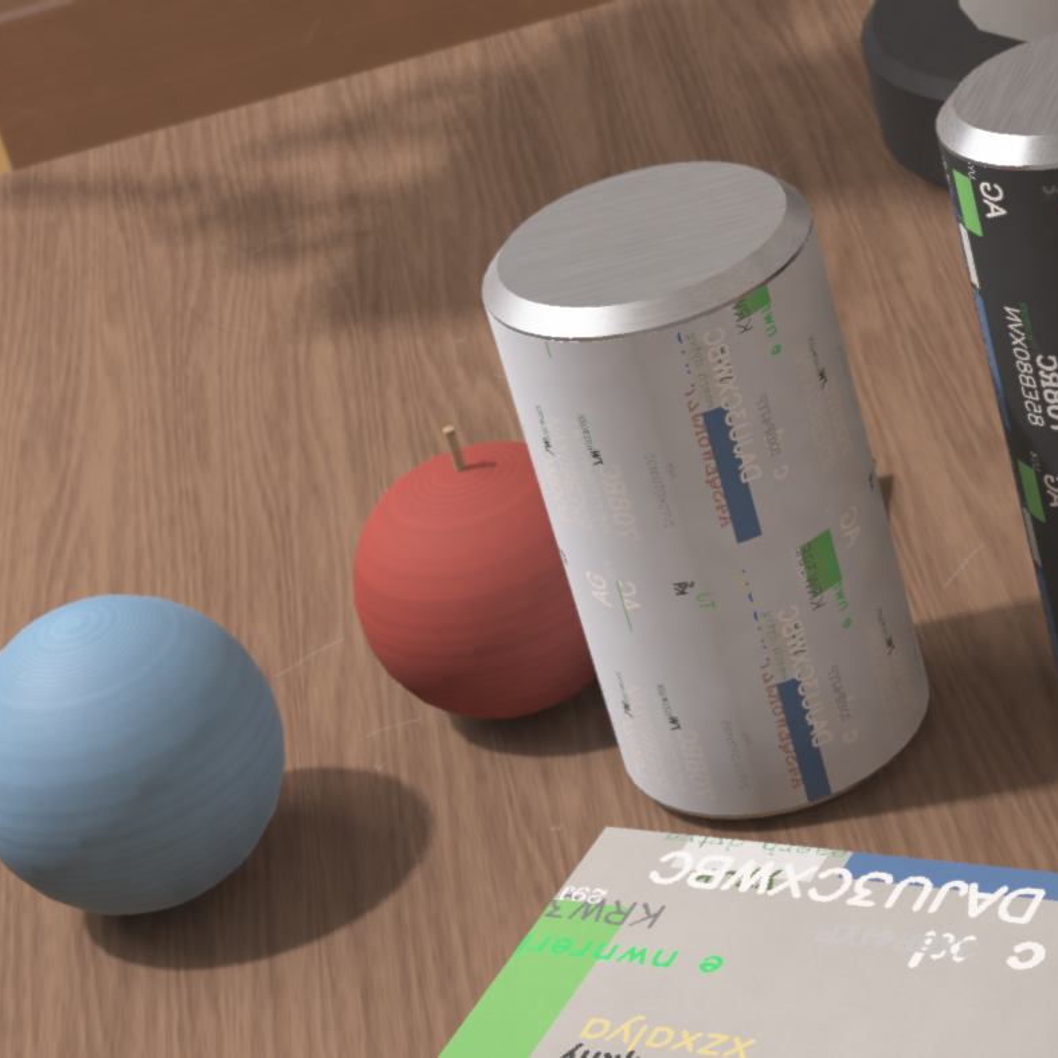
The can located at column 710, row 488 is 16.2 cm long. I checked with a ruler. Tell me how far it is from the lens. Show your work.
Actual span = 16.2 cm, as given
Edges: (627, 172), (787, 816)
Span in the image = √((787 - 627)² + (816 - 172)²) = 664 px
Focal length ≈ 3520 px
Depth = focal length · actual span / span in the image = 3520 · 16.2 / 664 = 85.9 cm
